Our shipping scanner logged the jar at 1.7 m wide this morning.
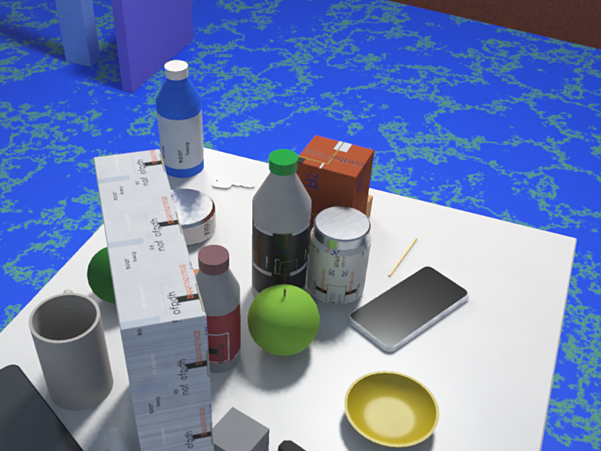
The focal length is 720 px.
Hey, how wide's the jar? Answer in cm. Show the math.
1.7 m can't be right, so I'll go by the picture.
Depth ≈ 79.8 cm
Edges: (309, 251), (368, 259)
Span in the image = √((368 − 309)² + (259 − 251)²) = 60 px
Actual span = depth × span in the image / focal length = 79.8 × 60 / 720 = 6.7 cm
